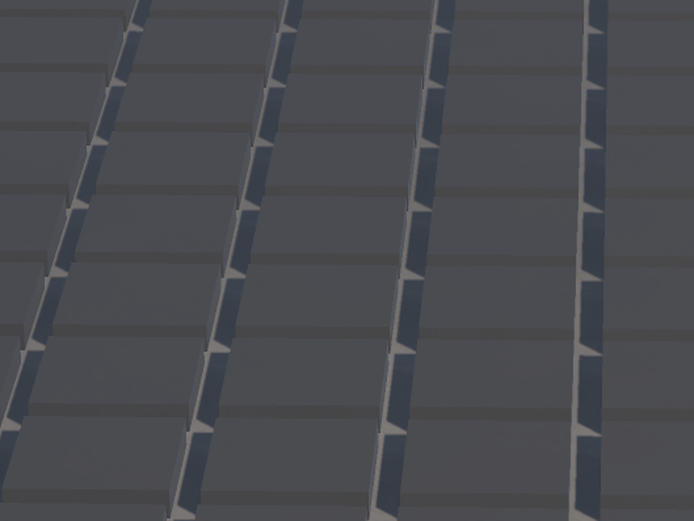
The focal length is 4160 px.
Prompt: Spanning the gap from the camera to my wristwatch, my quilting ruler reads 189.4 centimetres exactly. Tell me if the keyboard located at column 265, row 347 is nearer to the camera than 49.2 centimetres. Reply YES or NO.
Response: YES

